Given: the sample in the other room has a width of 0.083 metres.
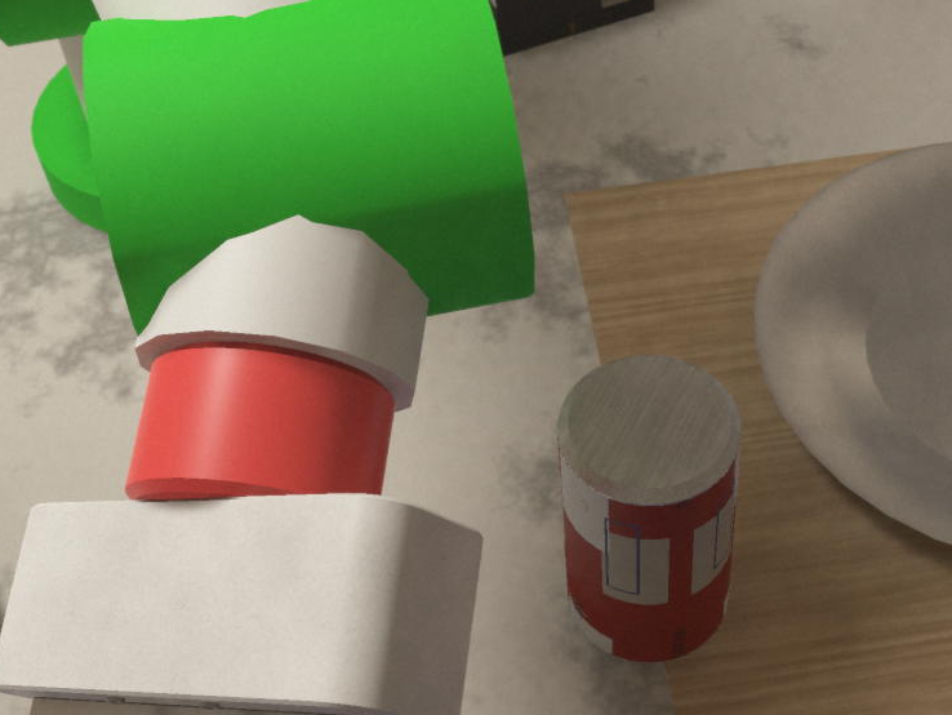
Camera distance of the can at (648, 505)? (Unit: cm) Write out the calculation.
Physical span ~ 6.2 cm
Endpoints: (563, 509), (734, 509)
Span in pixels = 734 - 563 = 171 px
Focal length ~ 1560 px
Distance from the camera = focal length * physical span / span in pixels = 1560 * 6.2 / 171 = 56.6 cm
